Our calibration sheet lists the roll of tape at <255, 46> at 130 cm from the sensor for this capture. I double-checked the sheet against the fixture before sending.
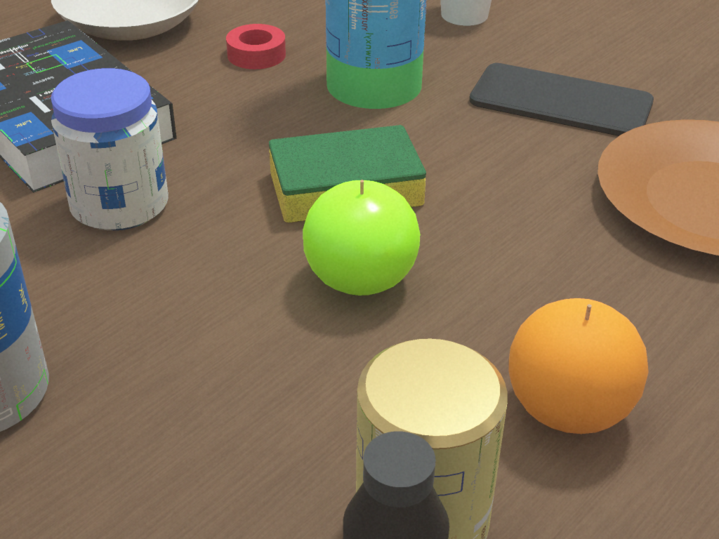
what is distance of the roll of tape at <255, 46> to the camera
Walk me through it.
Depth: about 130.0 cm (your figure)
So the depth is 130.0 cm.
